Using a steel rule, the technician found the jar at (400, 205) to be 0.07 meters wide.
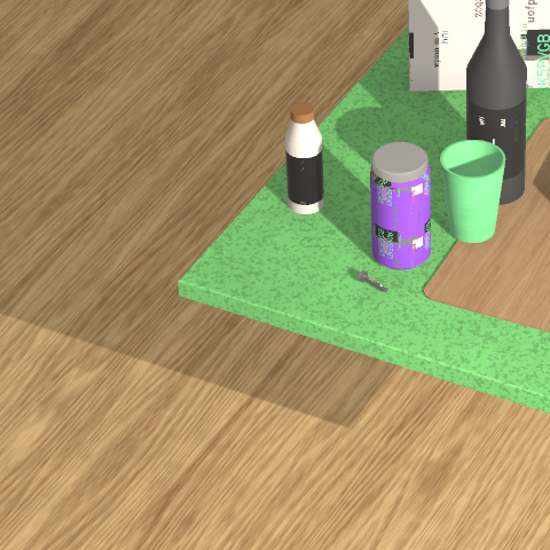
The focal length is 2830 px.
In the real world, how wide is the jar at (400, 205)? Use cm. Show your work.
Actual size = 7.0 cm (from the question)
No estimate is needed, so the answer is 7.0 cm.
